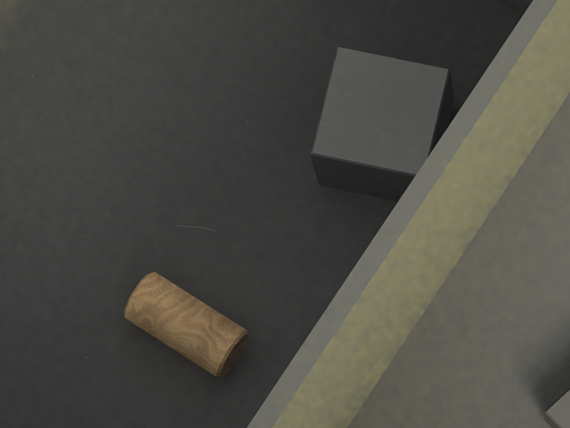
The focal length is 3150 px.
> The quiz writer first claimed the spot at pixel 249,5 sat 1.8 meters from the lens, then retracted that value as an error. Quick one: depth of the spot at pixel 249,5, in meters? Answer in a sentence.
The depth is 1.58 meters.
